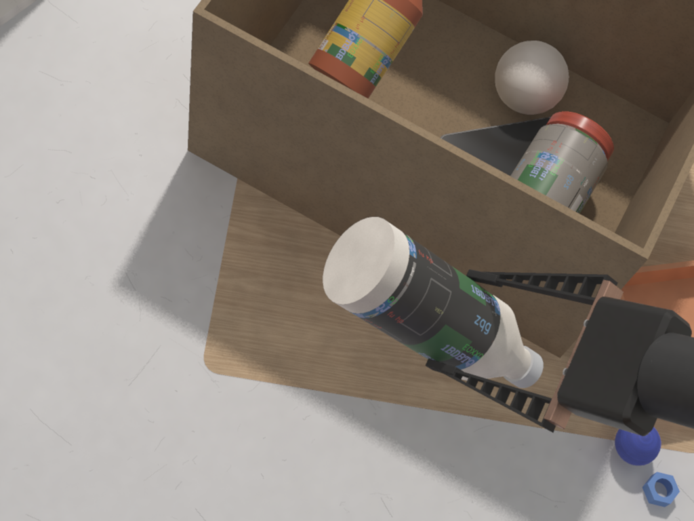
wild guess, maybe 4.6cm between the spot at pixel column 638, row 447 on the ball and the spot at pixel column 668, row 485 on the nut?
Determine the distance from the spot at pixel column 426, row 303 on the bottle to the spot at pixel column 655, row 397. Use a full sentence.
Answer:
Measured point to point, the spot at pixel column 426, row 303 on the bottle and the spot at pixel column 655, row 397 are 17.9cm apart.
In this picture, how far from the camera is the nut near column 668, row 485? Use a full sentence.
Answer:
The nut near column 668, row 485 has a depth from the camera of 104.9cm.
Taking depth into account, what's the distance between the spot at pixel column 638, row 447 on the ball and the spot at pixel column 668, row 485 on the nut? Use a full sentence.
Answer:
A straight line from the spot at pixel column 638, row 447 on the ball to the spot at pixel column 668, row 485 on the nut would be 5.3cm long.
